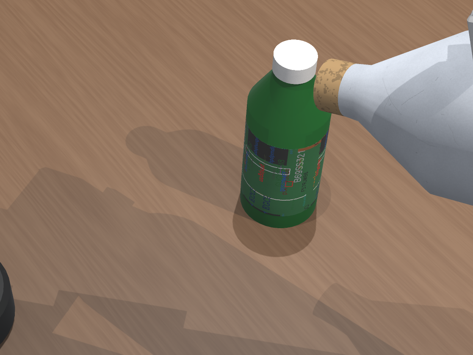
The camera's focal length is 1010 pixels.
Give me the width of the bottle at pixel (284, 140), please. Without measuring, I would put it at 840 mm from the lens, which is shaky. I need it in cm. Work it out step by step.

Depth ≈ 72.3 cm
Opposite edges: (245, 130), (327, 137)
Size in pixels = √((327 − 245)² + (137 − 130)²) = 82 px
True size = depth × size in pixels / focal length = 72.3 × 82 / 1010 = 5.9 cm
